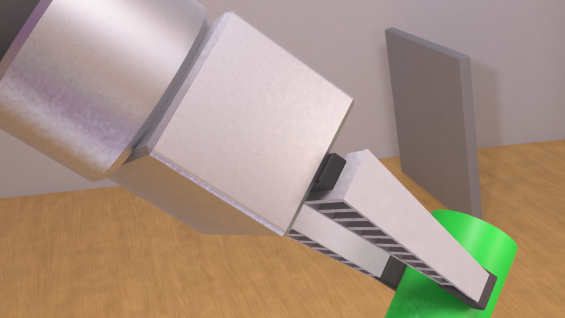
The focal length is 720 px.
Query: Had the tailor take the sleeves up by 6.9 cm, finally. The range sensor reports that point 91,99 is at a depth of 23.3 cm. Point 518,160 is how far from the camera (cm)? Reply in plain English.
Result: That's 252.1 cm.
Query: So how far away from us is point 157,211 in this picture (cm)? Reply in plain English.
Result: 265.6 cm from the camera.
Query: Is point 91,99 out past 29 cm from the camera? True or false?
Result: false
